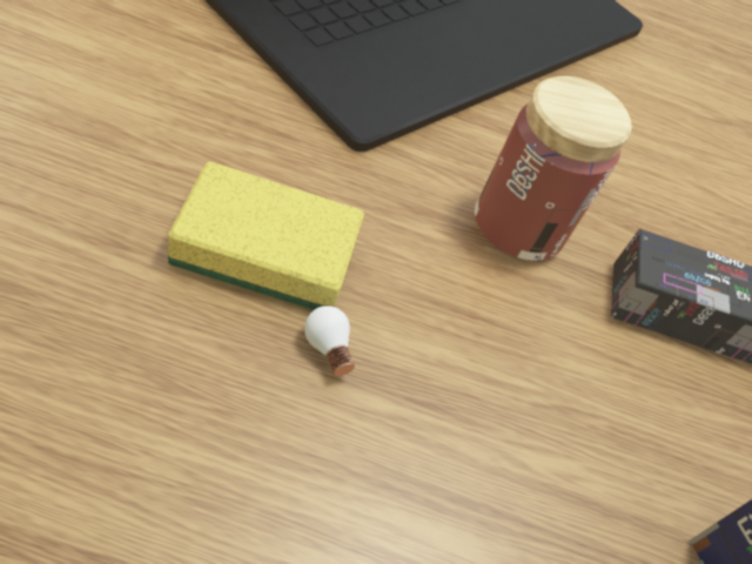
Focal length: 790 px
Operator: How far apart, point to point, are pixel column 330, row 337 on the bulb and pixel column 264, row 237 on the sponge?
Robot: I'd say 2.7 inches.
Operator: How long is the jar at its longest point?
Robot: 4.4 inches or so.
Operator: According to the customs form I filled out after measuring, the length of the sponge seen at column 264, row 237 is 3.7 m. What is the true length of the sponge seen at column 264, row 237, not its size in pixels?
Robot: 3.7 m can't be right. It looks like about 3.7 inches.
